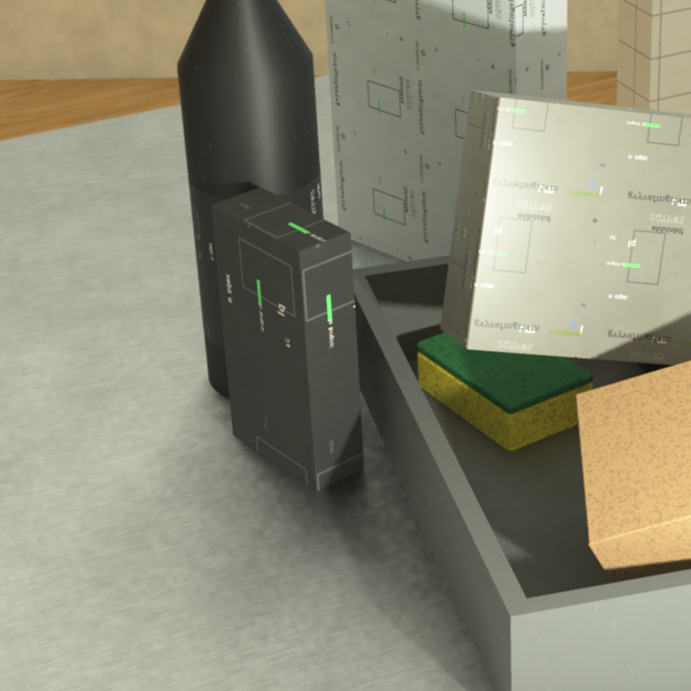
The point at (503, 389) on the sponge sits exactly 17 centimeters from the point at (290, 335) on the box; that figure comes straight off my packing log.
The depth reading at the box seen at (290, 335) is 127.1 centimeters.
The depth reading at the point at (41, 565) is 125.9 centimeters.
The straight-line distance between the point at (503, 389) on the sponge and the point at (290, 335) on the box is 17 centimeters.
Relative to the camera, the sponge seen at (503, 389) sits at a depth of 134.4 centimeters.
